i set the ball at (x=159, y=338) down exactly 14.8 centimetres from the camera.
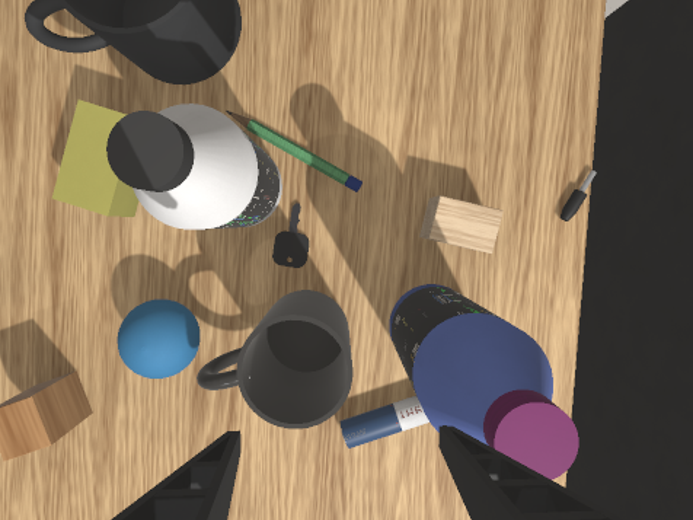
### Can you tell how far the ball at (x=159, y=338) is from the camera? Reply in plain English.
Based on your figure, 14.8 centimetres.

